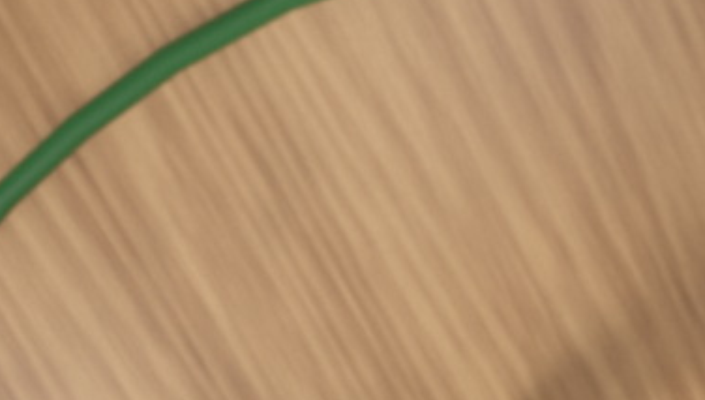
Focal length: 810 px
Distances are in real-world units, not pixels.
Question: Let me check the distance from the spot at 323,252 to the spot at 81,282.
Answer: About 1.7 inches.

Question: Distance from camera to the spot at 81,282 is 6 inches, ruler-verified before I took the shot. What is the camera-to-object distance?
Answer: 6 inches.

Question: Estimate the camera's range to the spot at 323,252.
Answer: About 5.5 inches.

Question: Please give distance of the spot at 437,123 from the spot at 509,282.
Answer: About 1.1 inches.

